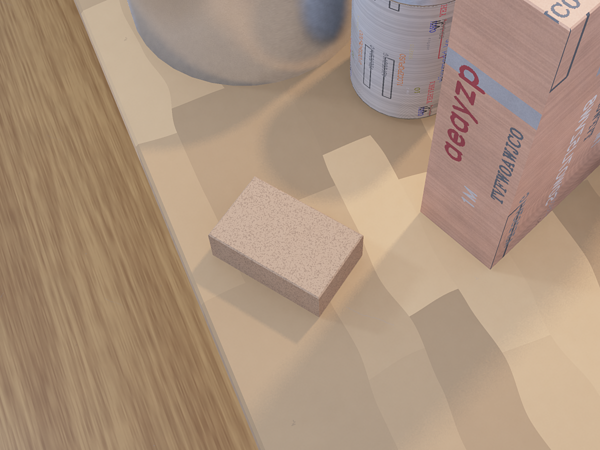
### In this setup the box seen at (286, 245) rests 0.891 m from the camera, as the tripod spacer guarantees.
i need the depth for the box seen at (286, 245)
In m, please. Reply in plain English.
It's 0.891 m away.

